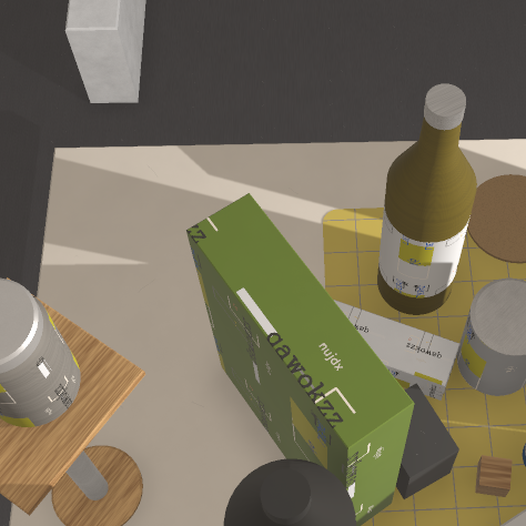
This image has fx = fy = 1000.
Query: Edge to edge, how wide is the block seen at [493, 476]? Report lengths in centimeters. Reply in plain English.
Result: I'd say 2.8 centimeters.
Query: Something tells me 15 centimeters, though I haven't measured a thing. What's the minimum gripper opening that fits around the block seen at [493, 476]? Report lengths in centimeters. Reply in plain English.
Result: Probably around 2.8 centimeters.
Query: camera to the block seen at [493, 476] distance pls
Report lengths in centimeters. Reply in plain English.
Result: Its depth is about 88.8 centimeters.
